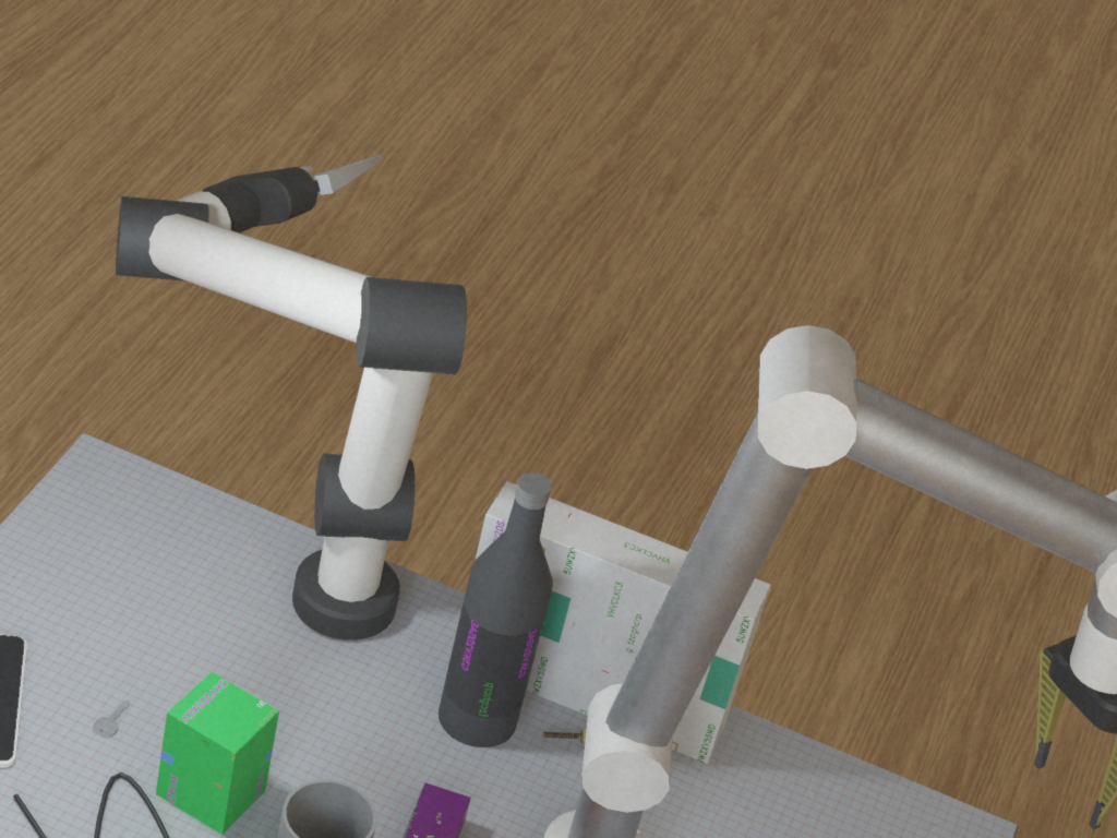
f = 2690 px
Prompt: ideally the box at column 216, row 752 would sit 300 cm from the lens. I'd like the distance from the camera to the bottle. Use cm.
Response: The camera is 242 centimeters from the bottle.

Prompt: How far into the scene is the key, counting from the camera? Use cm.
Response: Close to 246 centimeters.

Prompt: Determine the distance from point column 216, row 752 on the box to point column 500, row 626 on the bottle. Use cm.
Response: About 28 centimeters.

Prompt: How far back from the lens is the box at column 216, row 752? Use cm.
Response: 233 centimeters or so.

